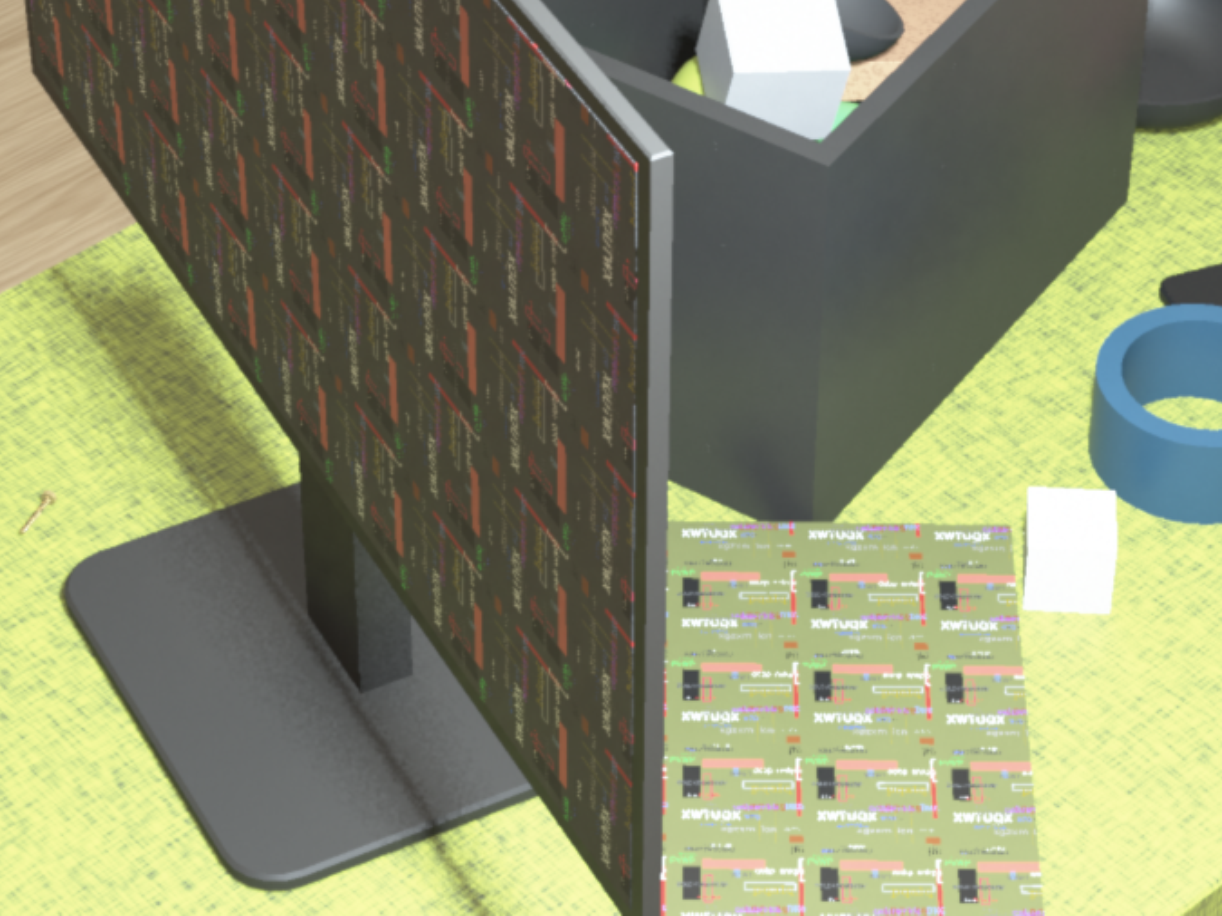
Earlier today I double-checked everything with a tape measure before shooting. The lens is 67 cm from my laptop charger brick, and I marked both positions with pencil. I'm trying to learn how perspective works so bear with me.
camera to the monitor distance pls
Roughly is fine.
165 cm.

